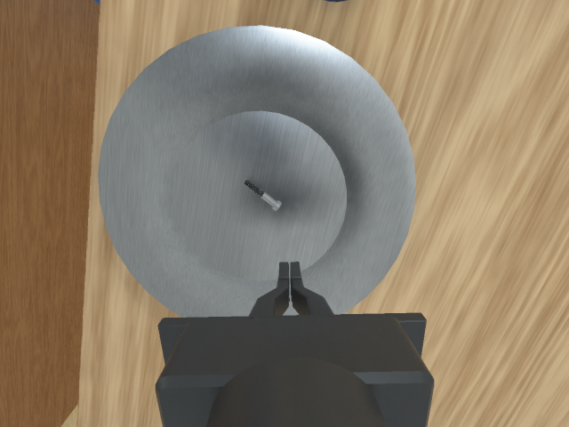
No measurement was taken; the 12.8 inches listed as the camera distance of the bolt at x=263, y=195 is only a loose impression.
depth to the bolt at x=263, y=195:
8.9 inches
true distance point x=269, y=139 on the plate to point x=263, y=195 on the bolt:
1.8 inches
